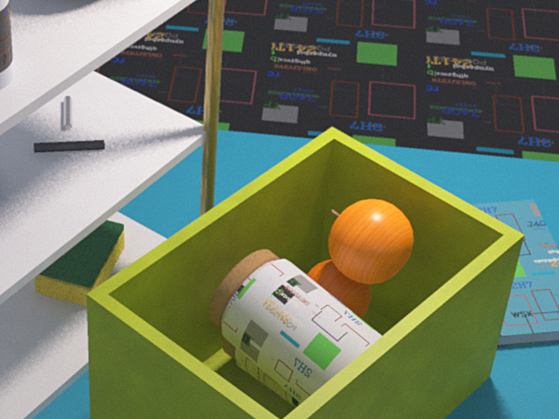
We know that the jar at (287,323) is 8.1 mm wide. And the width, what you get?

I think there's been a mix-up: it looks like 8.1 centimeters, not 8.1 mm.

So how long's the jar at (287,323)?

12 centimeters

